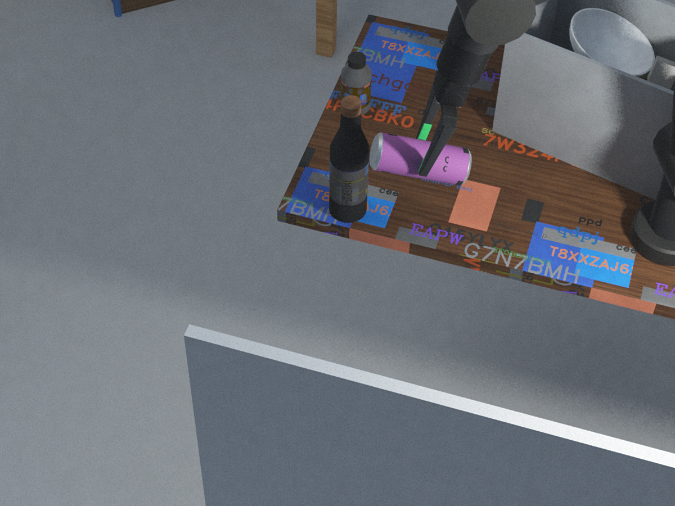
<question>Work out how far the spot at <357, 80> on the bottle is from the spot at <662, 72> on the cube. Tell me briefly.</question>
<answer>Somewhere around 0.49m.</answer>
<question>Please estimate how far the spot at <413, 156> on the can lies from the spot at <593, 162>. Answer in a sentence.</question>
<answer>I'd say 0.46m.</answer>
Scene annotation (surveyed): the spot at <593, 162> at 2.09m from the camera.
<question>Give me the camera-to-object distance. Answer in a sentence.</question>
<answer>That's 2.09m.</answer>
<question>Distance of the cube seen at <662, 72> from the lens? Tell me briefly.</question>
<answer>Depth: 1.98m.</answer>
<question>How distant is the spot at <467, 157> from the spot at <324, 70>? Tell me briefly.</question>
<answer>Straight line: 1.82m.</answer>
